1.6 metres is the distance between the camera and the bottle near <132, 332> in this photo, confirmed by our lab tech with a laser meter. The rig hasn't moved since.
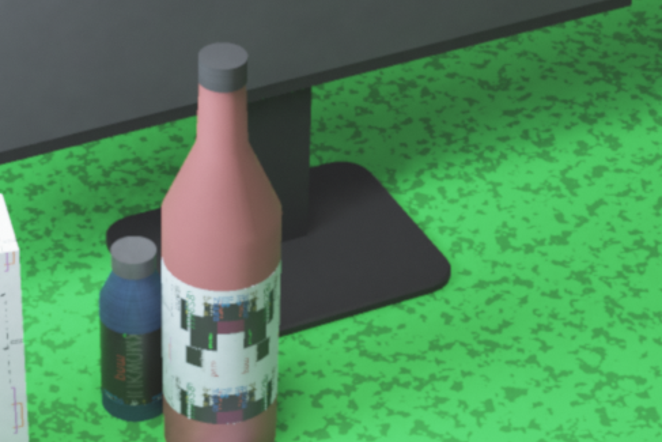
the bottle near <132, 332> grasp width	0.04 metres
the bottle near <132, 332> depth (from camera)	1.6 metres
